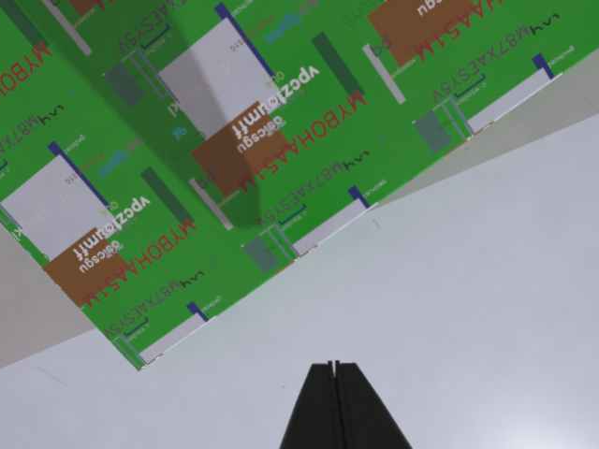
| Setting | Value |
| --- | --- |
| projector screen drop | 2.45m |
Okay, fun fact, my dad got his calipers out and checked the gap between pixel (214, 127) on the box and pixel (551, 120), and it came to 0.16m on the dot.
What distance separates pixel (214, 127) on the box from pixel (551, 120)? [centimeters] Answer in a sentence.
I get 16 cm.
